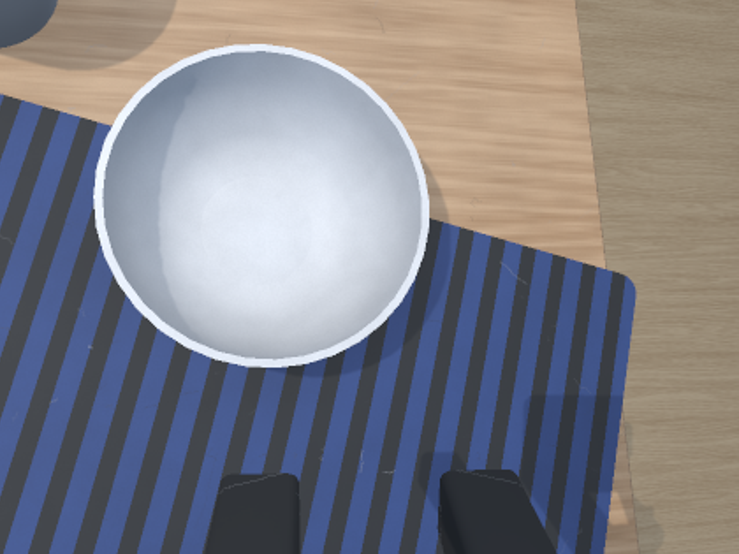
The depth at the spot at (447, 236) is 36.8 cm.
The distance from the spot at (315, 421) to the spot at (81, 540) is 11.6 cm.
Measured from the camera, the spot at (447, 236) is 36.8 cm away.
